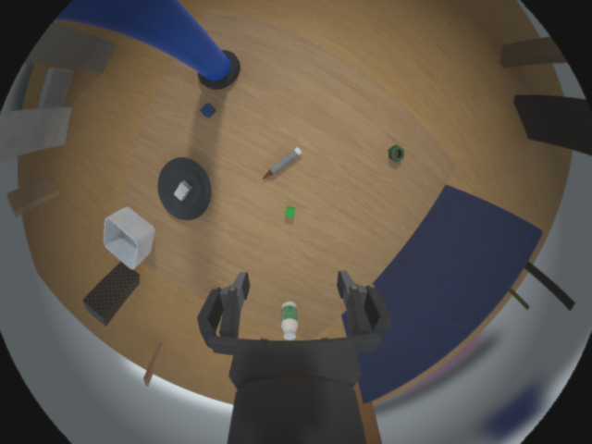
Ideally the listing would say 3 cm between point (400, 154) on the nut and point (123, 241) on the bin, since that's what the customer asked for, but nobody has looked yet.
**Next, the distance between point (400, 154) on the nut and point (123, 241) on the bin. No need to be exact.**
Around 77 cm.

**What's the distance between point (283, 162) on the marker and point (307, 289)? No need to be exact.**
Around 34 cm.

